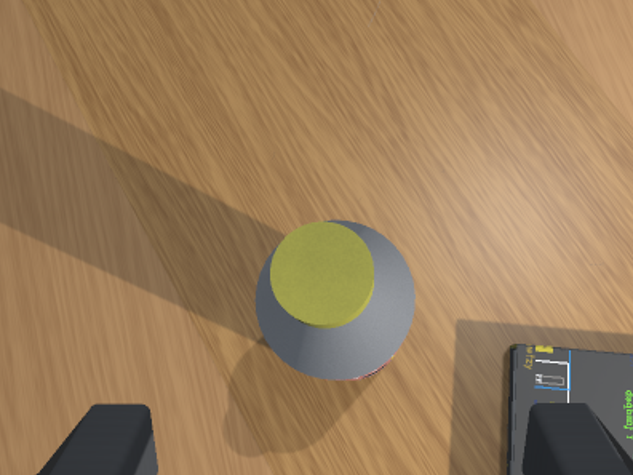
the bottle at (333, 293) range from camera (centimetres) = 17.1
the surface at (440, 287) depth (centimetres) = 34.3
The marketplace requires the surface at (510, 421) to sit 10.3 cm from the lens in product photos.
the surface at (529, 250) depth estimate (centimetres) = 34.2
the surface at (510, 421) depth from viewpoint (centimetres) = 32.1
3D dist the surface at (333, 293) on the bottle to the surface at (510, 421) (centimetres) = 19.8
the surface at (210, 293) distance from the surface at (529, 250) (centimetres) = 18.7
